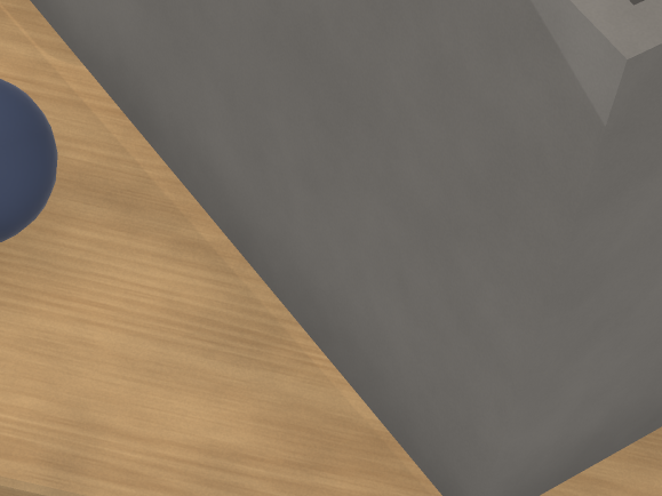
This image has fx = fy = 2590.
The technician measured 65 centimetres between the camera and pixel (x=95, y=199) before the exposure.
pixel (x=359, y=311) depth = 60 centimetres
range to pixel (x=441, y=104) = 54 centimetres
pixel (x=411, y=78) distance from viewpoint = 54 centimetres
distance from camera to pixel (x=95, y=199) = 65 centimetres
